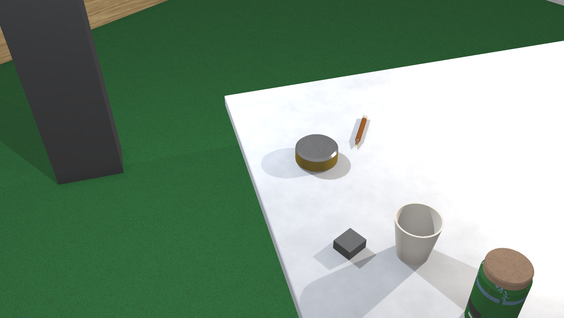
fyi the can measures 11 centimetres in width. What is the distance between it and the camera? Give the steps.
Actual span: about 11.0 cm, as given
Edges: (295, 153), (337, 153)
Apparent span = 337 - 295 = 42 px
Focal length: about 560 px
Distance from the camera = focal length * actual span / apparent span = 560 * 11.0 / 42 = 146.7 cm
